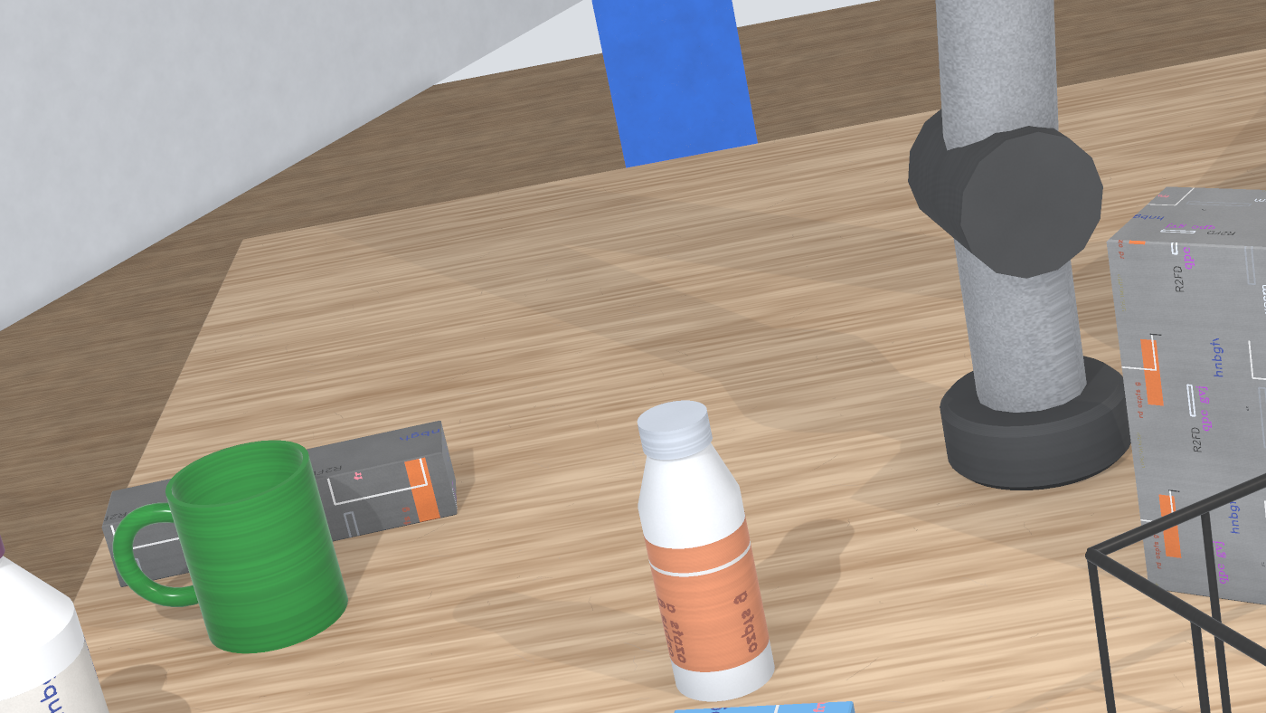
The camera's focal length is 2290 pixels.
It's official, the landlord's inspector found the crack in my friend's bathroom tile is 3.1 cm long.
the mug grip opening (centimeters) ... 10.8
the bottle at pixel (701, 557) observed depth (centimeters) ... 96.8
